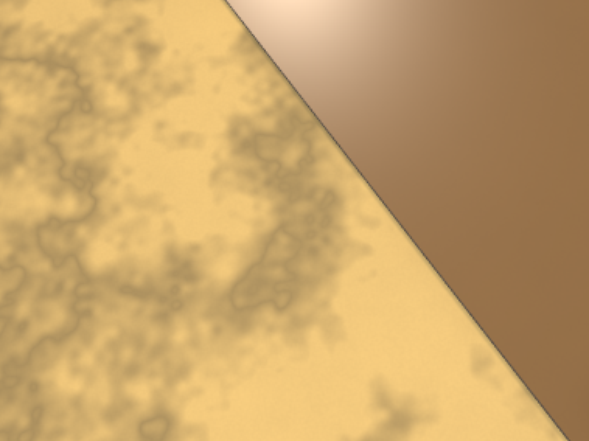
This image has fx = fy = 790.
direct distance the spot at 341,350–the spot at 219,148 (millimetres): 68
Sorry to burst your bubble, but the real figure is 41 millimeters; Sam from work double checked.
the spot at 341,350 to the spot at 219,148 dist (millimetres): 41
